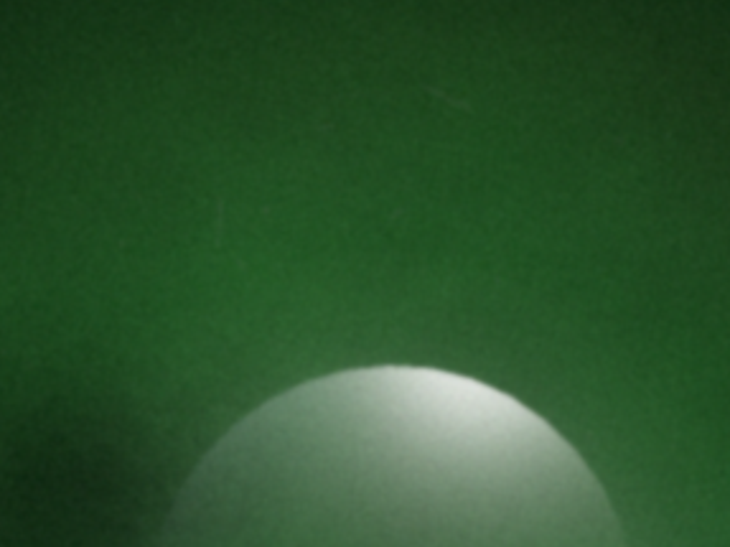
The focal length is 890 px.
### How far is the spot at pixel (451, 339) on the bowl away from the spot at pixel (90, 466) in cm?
approx. 5.3 centimetres

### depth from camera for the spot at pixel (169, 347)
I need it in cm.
approx. 12 centimetres

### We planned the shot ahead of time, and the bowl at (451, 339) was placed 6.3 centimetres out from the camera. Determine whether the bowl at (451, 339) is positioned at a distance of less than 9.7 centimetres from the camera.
yes

